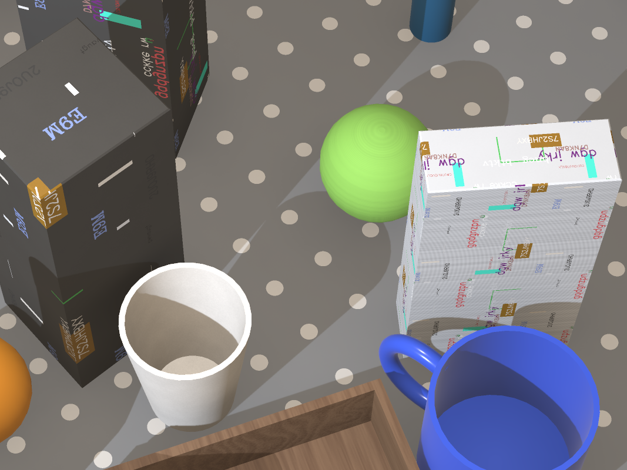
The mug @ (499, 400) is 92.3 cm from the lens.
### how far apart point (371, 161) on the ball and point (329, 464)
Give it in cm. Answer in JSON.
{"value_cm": 16.5}

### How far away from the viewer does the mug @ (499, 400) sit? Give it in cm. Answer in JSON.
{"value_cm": 92.3}

